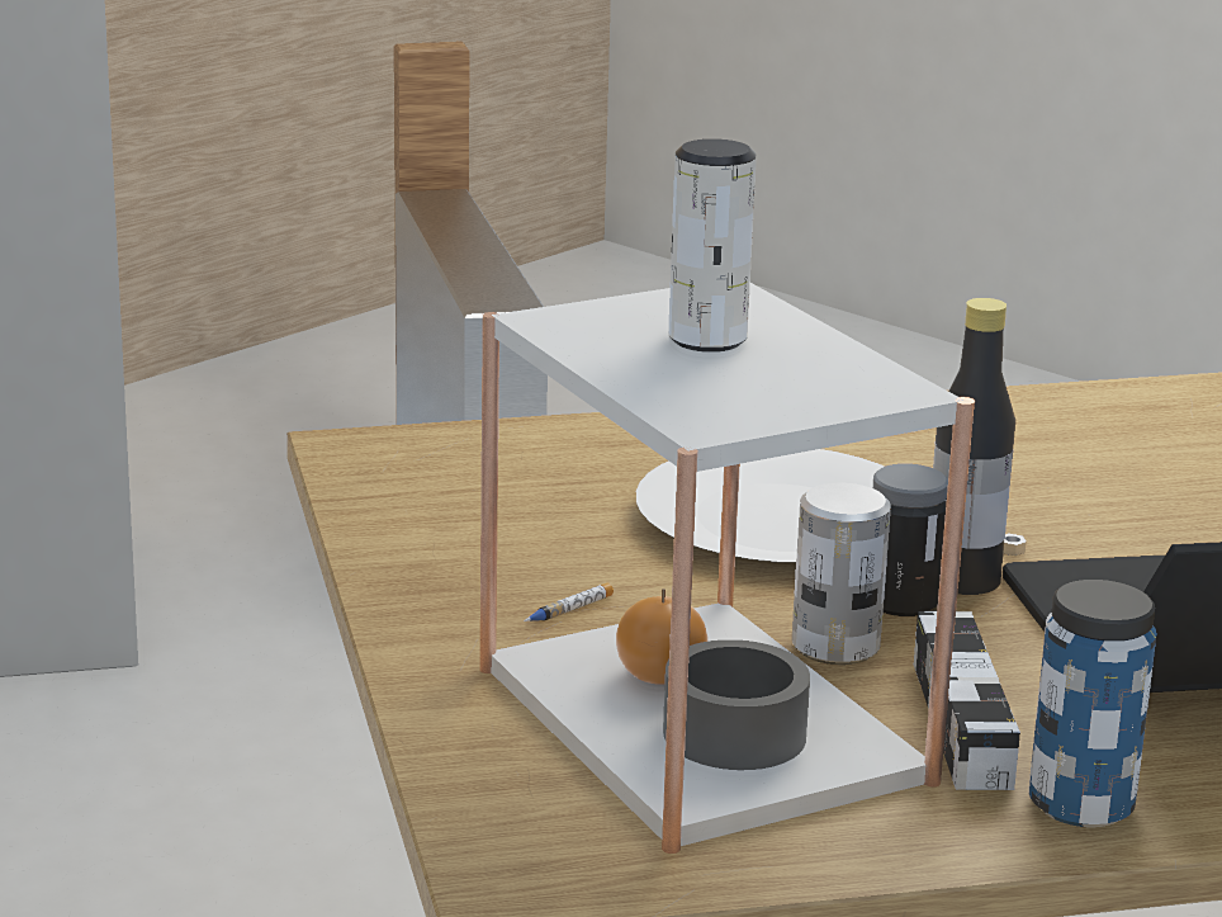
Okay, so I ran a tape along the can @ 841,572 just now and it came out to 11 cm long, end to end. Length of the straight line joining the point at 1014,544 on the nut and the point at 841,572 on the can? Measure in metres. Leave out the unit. 0.22
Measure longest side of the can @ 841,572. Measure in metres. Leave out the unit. 0.11
